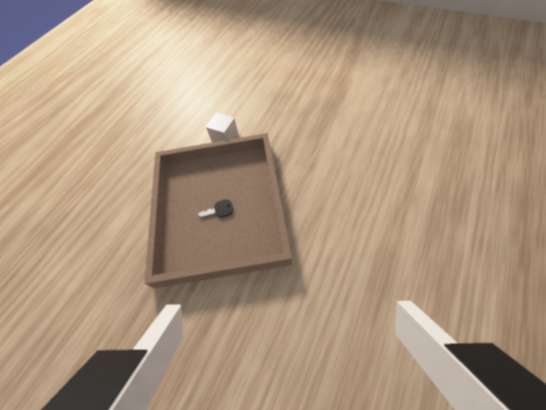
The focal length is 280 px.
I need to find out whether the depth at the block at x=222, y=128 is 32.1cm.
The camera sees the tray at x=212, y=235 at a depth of 32.6cm.
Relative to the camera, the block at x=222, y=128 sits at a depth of 37.5cm.
